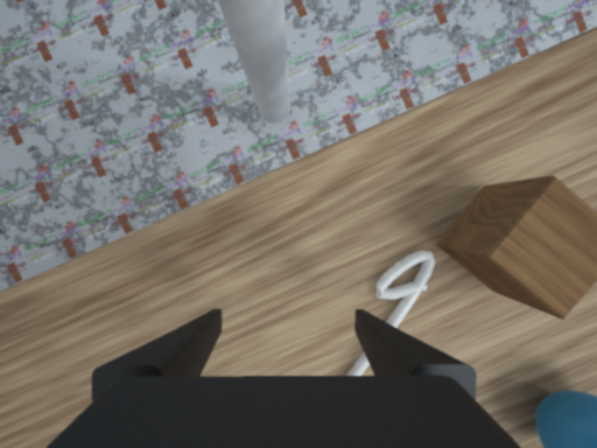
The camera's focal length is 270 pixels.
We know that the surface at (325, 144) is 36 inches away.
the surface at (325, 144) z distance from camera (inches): 36
